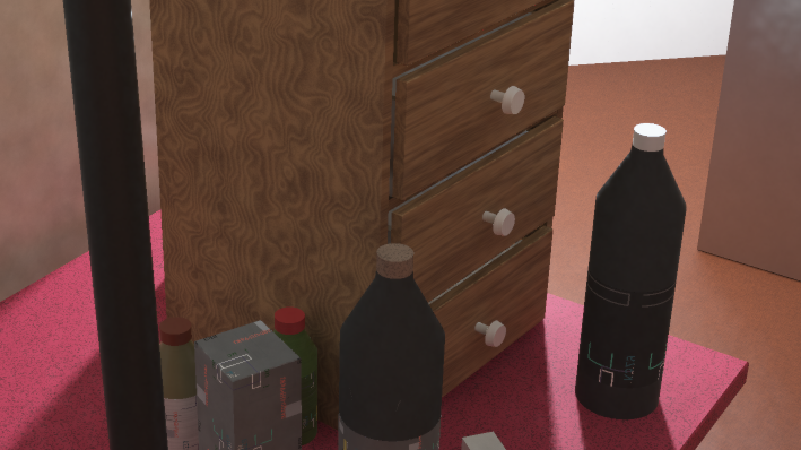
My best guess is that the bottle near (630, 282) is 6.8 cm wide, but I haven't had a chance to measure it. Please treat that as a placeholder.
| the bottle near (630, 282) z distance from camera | 135.5 cm |
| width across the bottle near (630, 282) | 8.4 cm |
